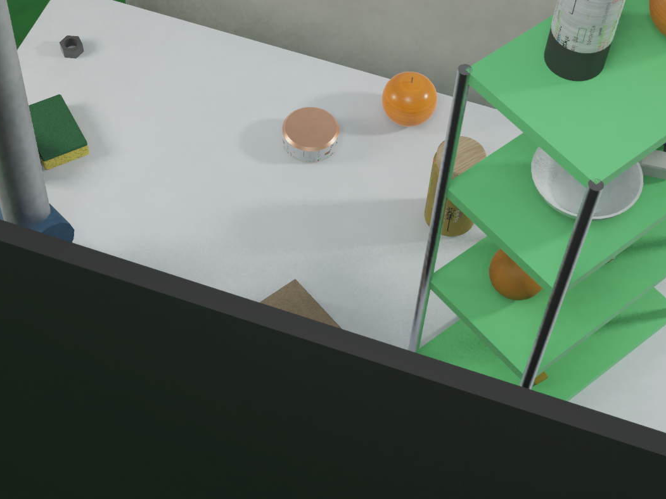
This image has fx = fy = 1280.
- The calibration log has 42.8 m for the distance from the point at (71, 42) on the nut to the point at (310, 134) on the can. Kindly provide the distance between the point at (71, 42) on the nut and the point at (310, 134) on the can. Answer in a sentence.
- It looks closer to 42.8 centimeters, so I'd double-check that 42.8 m.
